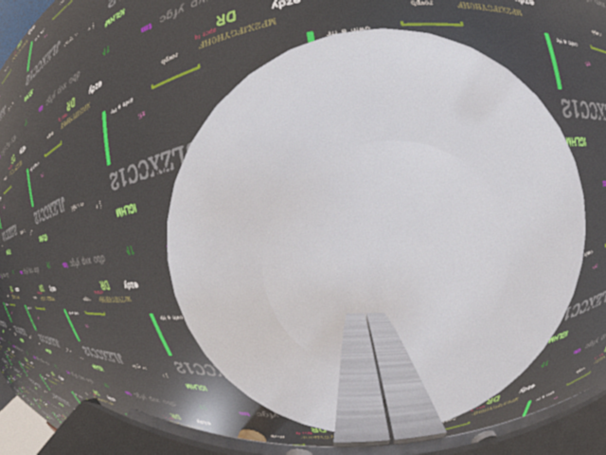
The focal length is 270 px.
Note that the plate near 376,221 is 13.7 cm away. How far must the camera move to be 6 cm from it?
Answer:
7.7 cm
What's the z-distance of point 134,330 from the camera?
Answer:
approximately 19.4 cm
